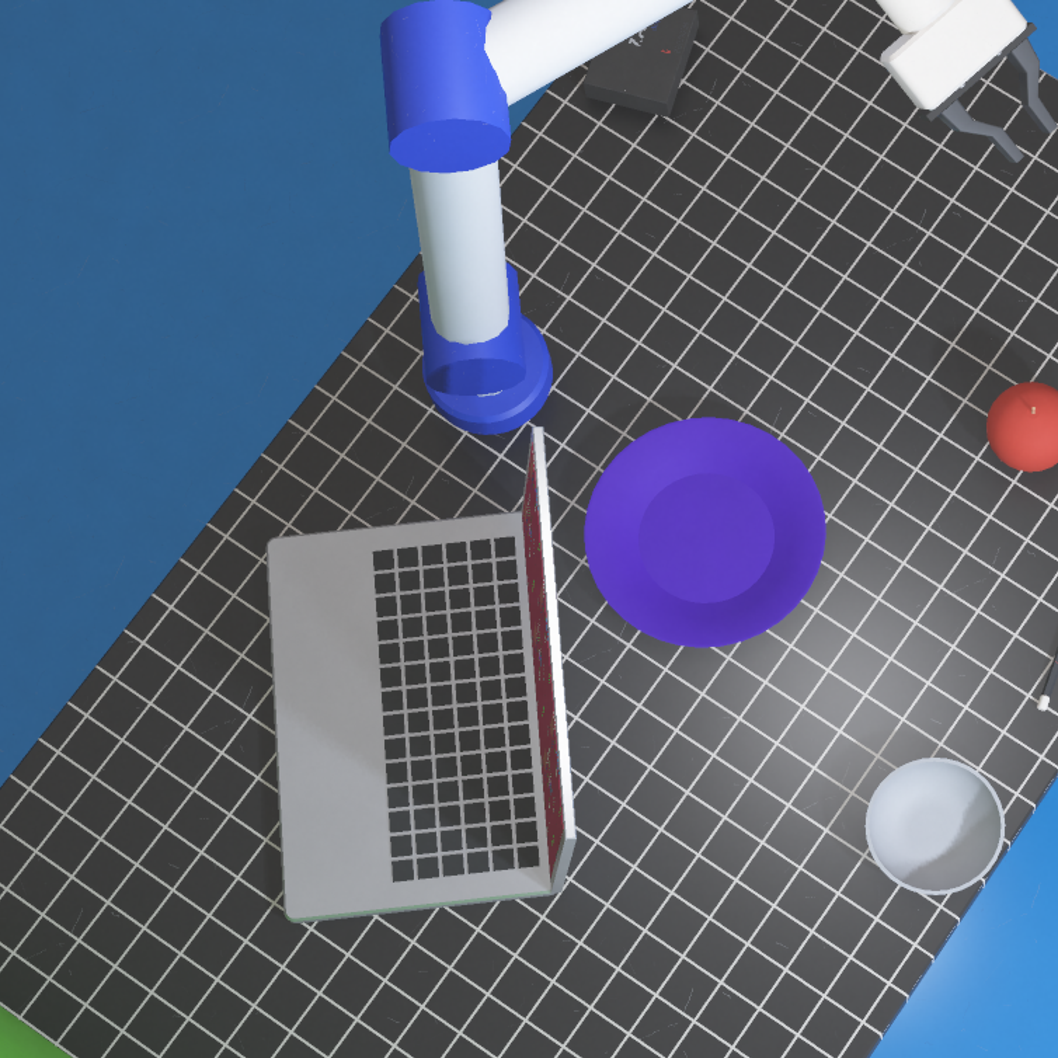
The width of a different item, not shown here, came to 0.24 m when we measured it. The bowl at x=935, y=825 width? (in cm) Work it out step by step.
Depth ≈ 214.5 cm
Edges: (866, 826), (1003, 826)
Size in pixels = 1003 - 866 = 137 px
Focal length ≈ 2830 px
Physical size = depth · size in pixels / focal length = 214.5 · 137 / 2830 = 10.4 cm
